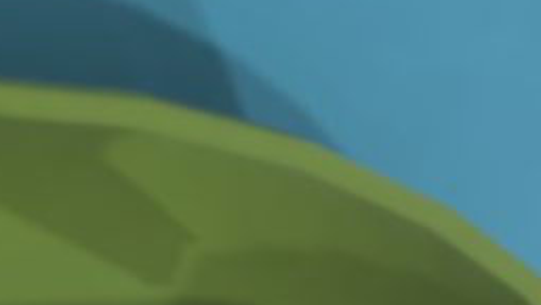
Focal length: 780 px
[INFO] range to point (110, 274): 0.14 metres
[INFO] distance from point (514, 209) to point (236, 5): 0.068 metres
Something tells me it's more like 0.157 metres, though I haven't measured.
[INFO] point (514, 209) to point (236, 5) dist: 0.068 metres
